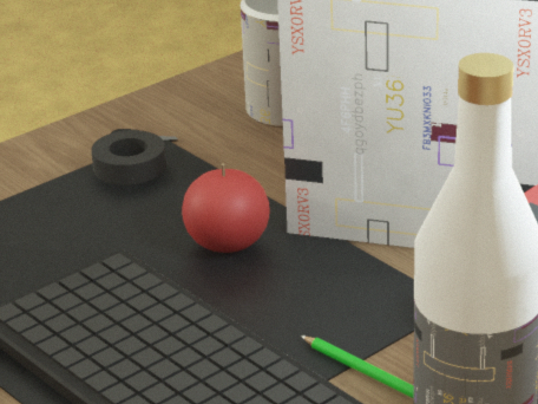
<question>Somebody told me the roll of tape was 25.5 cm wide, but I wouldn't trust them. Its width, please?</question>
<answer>Probably around 5.9 cm.</answer>
